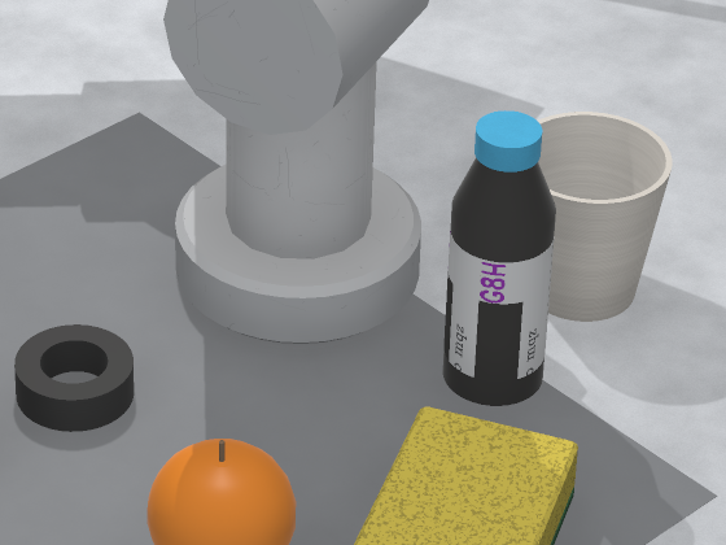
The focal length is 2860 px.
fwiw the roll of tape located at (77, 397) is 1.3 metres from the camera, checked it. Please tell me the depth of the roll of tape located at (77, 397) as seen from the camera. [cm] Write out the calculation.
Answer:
Depth = 130.0 cm (given)
No estimate is needed, so the answer is 130.0 cm.
